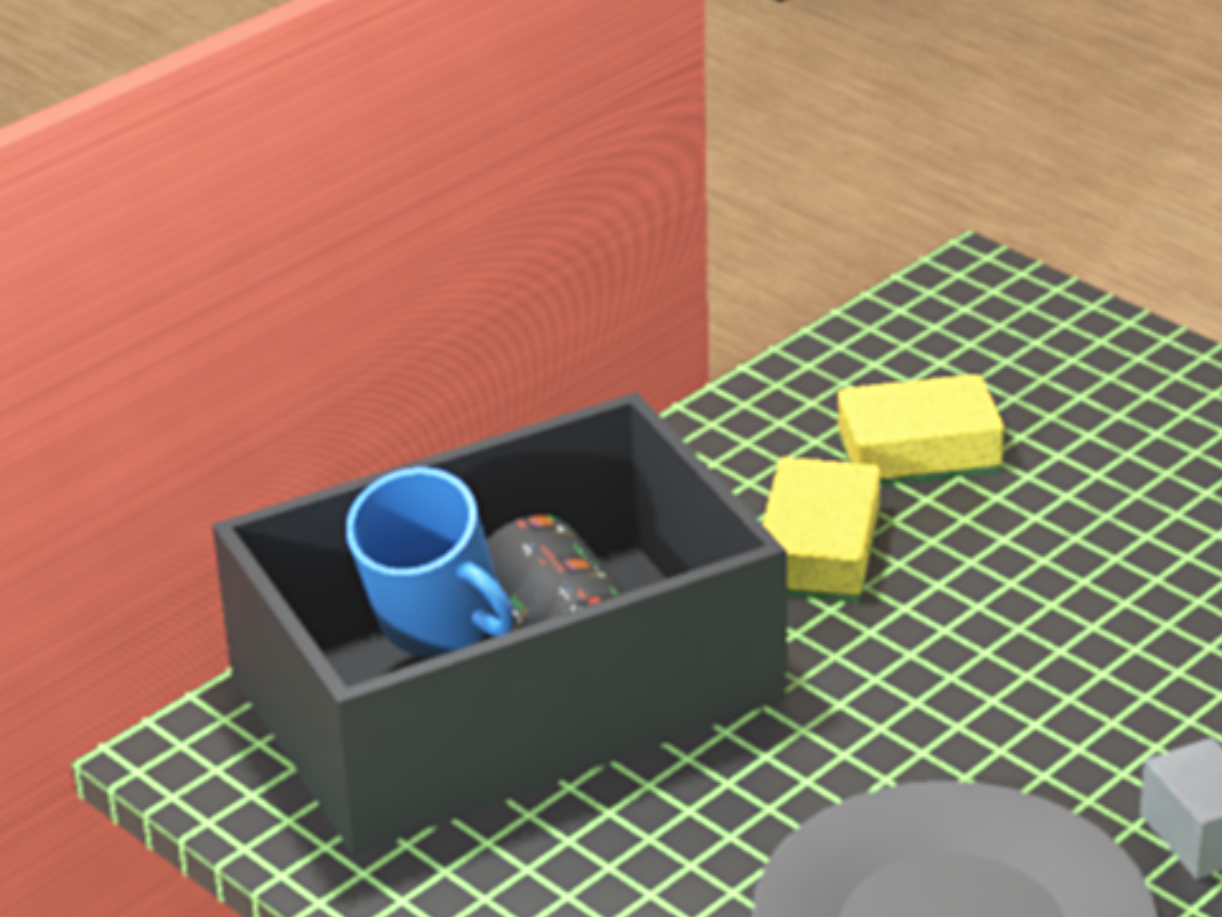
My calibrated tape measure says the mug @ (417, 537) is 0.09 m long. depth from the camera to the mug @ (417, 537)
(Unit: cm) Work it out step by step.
Real size = 9.0 cm (your figure)
Edge pixels: (394, 476), (457, 648)
Apparent size = sqrt((457 - 394)^2 + (648 - 476)^2) = 183 px
Focal length ≈ 3140 px
Distance from the camera = focal length * real size / apparent size = 3140 * 9.0 / 183 = 154.4 cm
